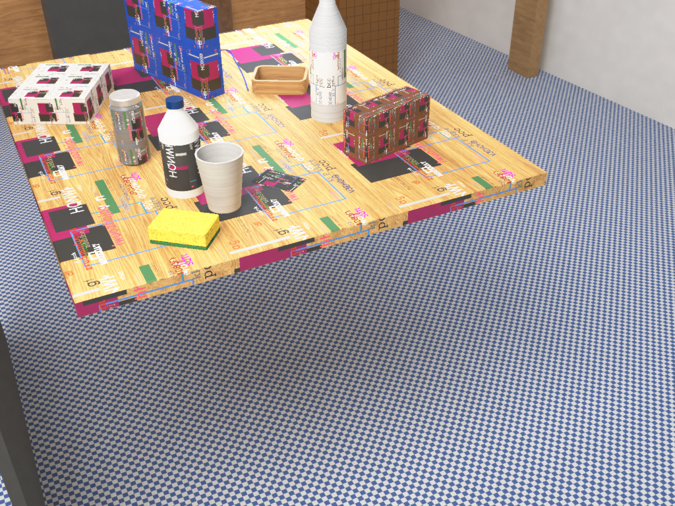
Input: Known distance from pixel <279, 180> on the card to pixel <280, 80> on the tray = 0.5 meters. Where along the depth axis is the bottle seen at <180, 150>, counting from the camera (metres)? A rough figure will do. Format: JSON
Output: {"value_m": 1.4}
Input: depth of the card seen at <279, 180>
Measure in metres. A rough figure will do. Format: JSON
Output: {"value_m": 1.5}
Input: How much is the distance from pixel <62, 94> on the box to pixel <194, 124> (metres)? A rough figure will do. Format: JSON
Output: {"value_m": 0.5}
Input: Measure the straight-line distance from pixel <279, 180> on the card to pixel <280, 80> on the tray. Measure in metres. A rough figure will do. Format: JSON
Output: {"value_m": 0.5}
